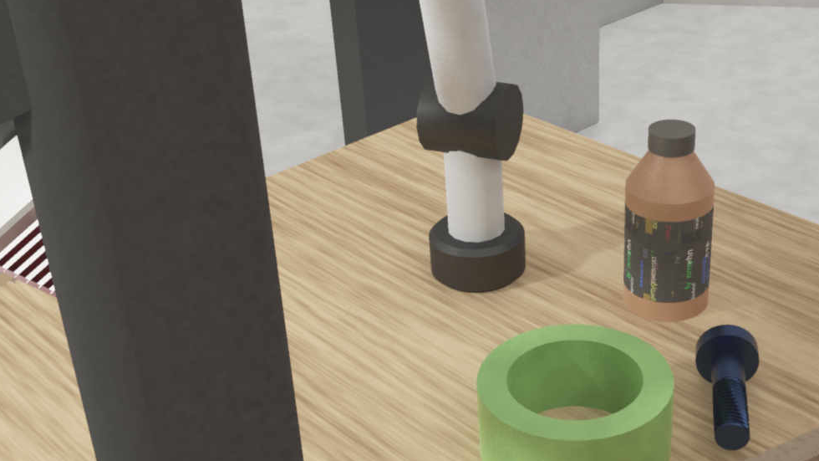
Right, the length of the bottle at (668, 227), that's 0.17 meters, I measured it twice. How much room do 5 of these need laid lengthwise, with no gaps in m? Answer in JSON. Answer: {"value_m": 0.85}
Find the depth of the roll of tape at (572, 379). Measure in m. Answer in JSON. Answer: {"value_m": 0.914}
